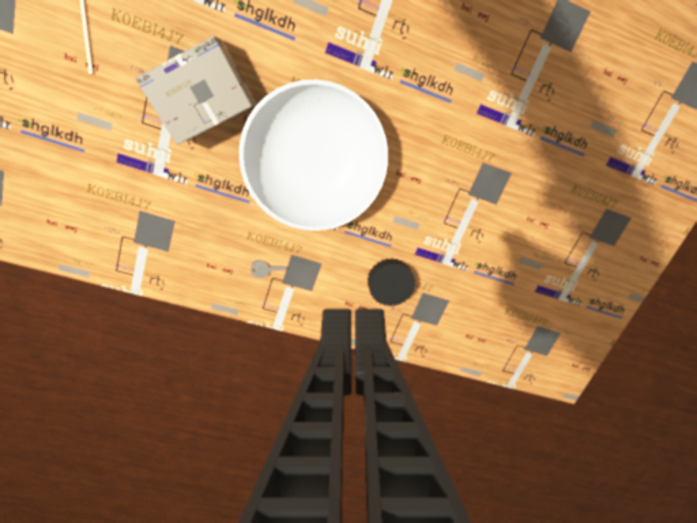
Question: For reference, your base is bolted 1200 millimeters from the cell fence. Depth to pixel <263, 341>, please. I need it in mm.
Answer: 1553 millimeters

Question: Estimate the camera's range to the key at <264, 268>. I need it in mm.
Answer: 464 millimeters

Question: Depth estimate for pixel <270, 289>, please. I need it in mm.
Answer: 478 millimeters

